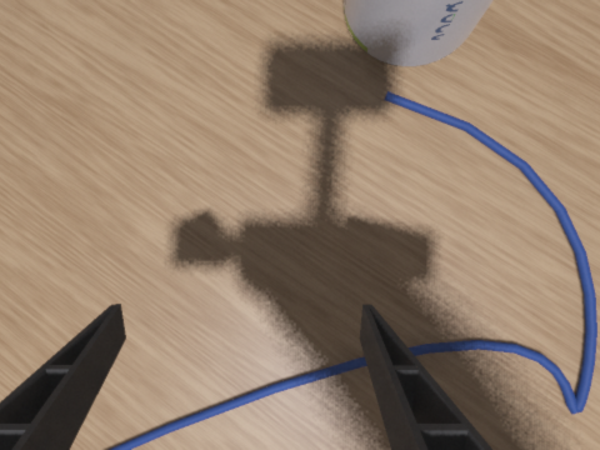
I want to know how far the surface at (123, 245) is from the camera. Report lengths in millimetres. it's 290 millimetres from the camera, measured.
290mm

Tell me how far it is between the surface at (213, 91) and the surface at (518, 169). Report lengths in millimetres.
214mm

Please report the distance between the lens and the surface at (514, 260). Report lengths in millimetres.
274mm

